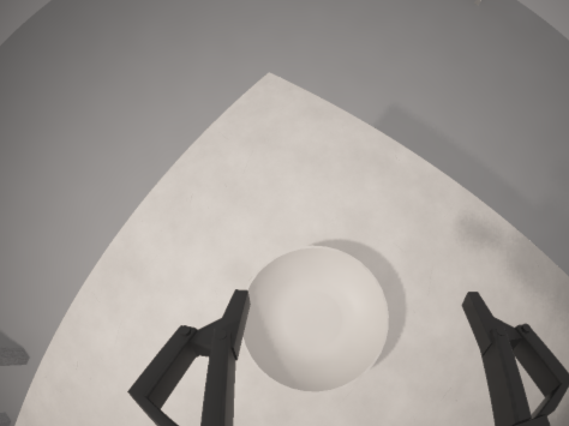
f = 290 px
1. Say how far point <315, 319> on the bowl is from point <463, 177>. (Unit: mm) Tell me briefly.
About 1217 mm.
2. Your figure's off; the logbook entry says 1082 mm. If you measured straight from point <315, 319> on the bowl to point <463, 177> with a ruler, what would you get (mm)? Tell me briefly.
Straight line: 1082 mm.
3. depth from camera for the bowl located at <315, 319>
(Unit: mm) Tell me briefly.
317 mm from the camera.
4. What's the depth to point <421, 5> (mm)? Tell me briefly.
That's 1603 mm.
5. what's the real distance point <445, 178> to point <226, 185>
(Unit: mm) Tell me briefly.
315 mm
